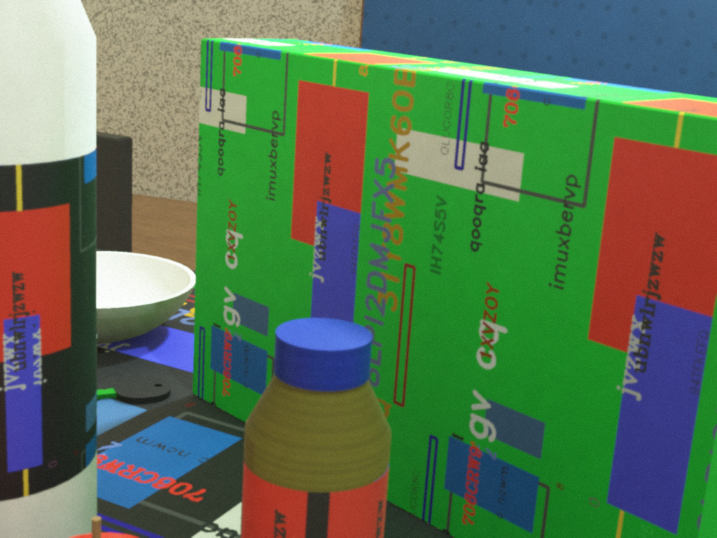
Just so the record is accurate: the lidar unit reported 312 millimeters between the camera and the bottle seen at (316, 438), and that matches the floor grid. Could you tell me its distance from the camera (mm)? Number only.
312
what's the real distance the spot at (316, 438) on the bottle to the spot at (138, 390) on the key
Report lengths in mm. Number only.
235
